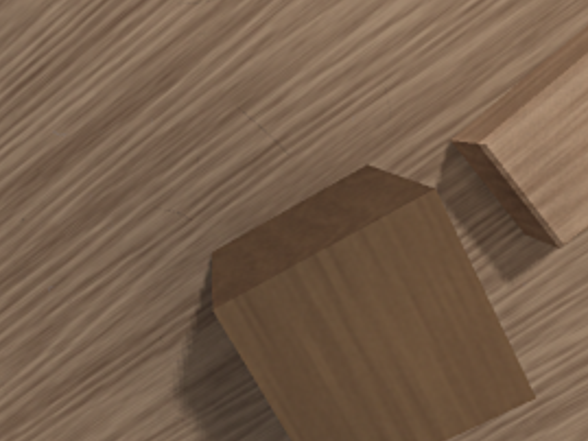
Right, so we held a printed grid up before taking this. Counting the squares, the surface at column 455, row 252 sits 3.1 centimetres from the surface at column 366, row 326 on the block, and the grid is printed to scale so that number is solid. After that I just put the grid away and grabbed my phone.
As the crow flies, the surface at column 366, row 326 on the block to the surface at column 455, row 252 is 3.1 centimetres.
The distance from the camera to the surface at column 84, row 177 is 24 centimetres.
